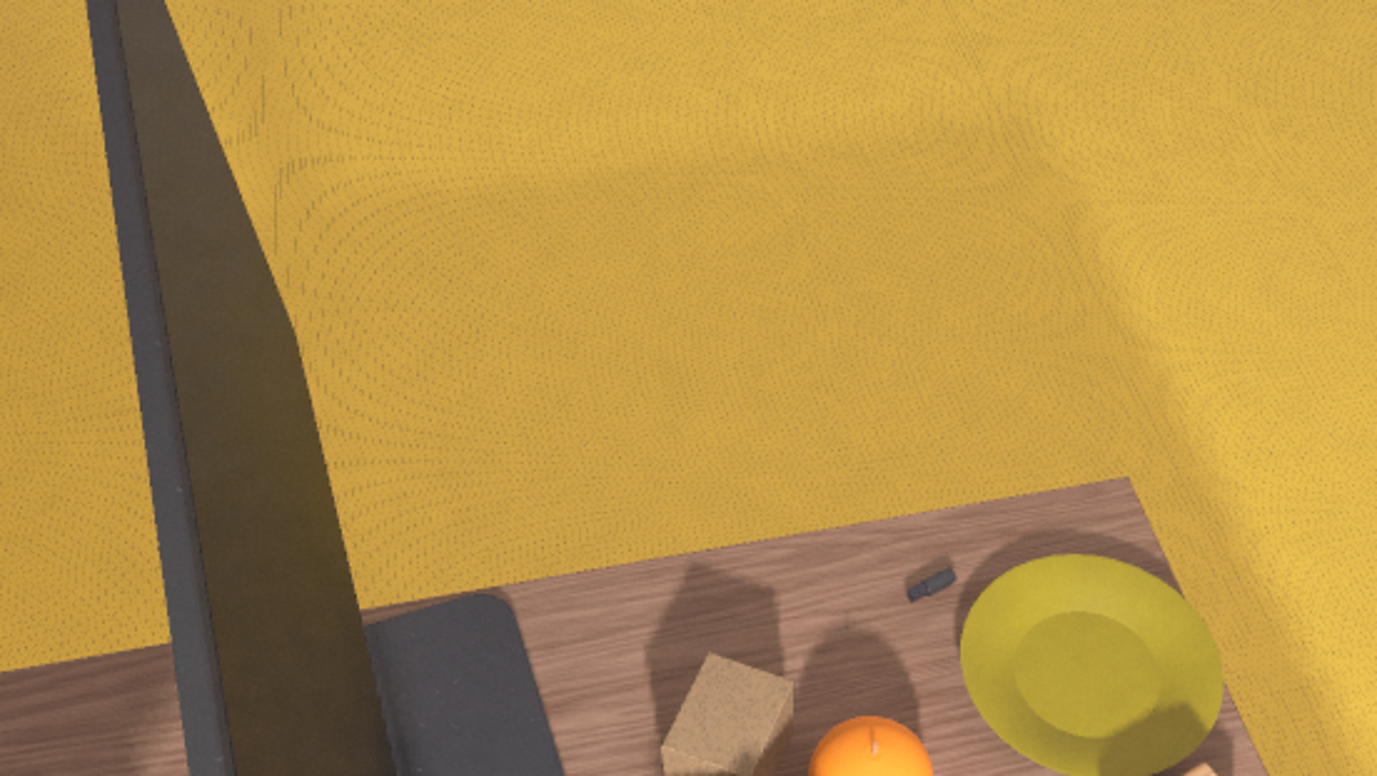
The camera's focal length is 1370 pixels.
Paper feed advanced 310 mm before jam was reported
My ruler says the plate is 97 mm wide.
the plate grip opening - 97 mm.
